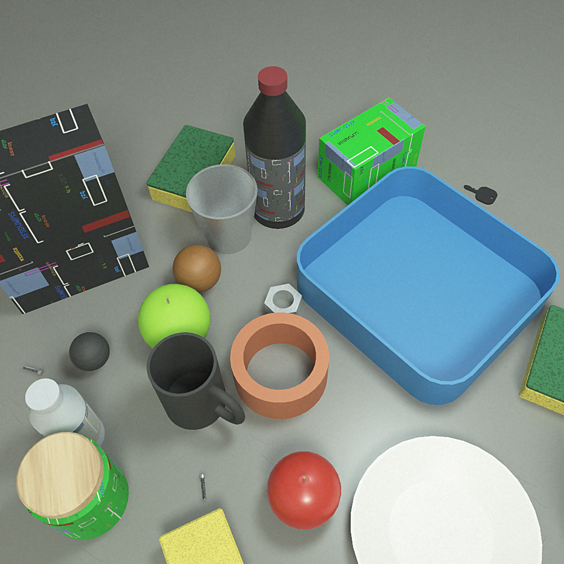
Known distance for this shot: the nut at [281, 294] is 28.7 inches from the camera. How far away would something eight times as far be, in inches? 229.6
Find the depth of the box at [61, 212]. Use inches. 24.9
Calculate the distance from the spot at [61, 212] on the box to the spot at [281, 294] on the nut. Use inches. 10.2
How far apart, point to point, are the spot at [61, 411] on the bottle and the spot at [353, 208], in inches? 15.7
